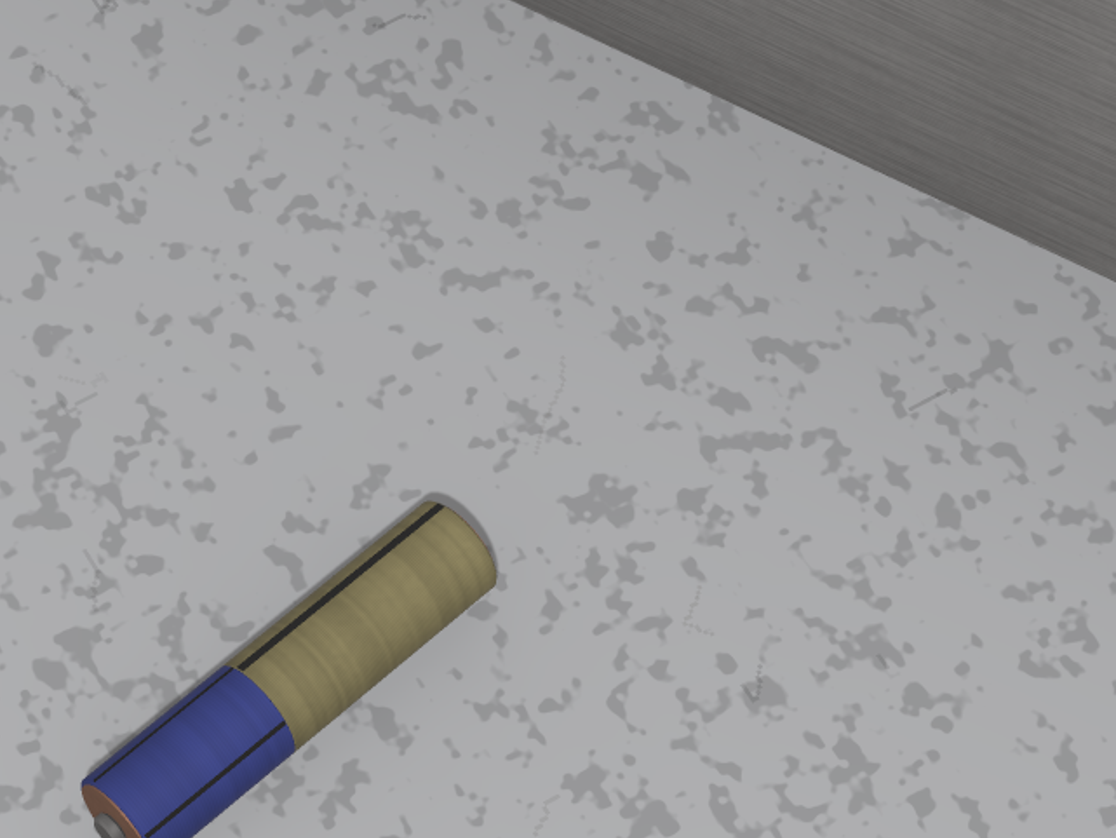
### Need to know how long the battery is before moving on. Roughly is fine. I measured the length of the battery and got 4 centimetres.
4 centimetres

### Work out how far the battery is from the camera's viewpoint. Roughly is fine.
approximately 28 centimetres

